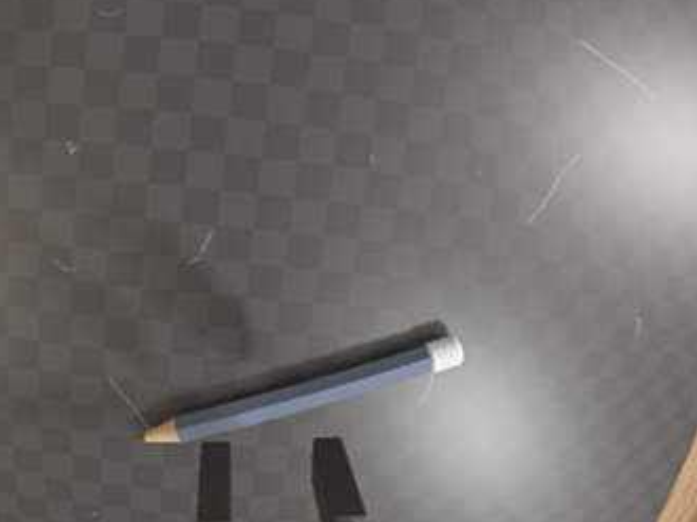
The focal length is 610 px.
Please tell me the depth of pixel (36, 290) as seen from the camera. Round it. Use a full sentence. The range from the camera to pixel (36, 290) is 15 cm.
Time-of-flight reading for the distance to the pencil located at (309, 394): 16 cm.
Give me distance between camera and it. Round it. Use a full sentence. The range from the camera to the pencil located at (309, 394) is 16 cm.
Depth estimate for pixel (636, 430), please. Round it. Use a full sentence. The distance from the camera to pixel (636, 430) is 20 cm.
